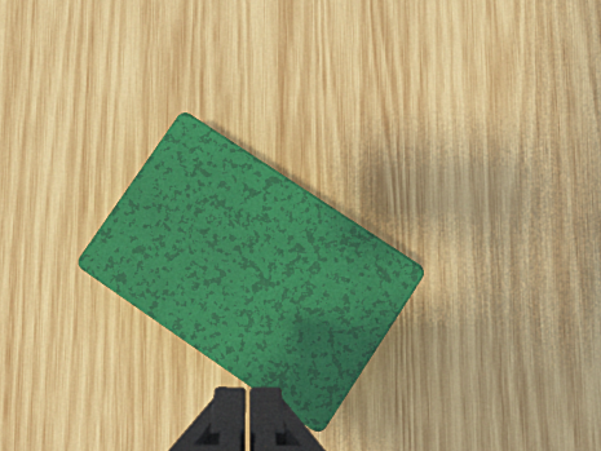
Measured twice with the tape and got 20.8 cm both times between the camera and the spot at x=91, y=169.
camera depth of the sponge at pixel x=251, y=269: 18.3 cm.
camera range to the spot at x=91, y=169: 20.8 cm.
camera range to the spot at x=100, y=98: 21.1 cm.
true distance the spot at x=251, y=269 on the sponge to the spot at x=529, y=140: 11.4 cm.
